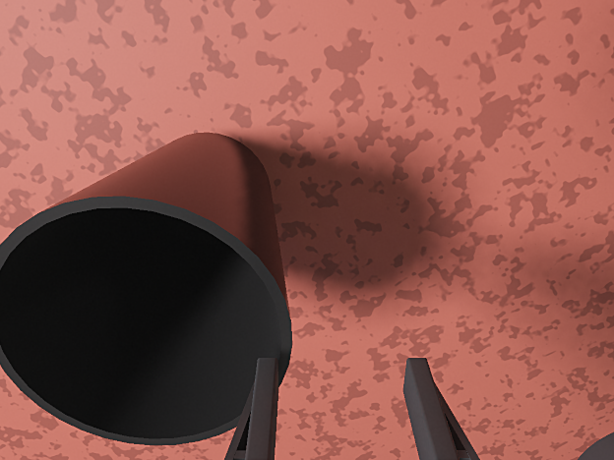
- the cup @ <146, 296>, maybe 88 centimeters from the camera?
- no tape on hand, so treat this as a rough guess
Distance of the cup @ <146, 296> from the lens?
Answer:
Approximately 19 centimeters
